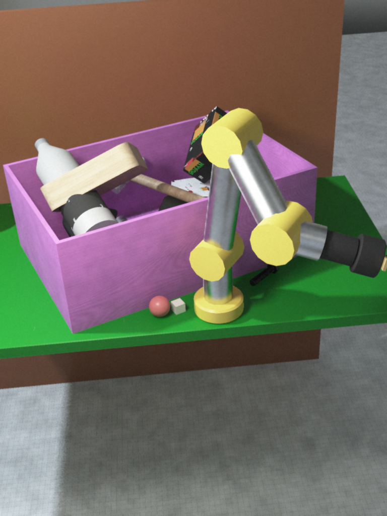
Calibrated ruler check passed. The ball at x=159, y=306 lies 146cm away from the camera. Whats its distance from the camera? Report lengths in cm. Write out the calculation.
Depth = 146.0 cm (from the question)
No estimate is needed, so the answer is 146.0 cm.
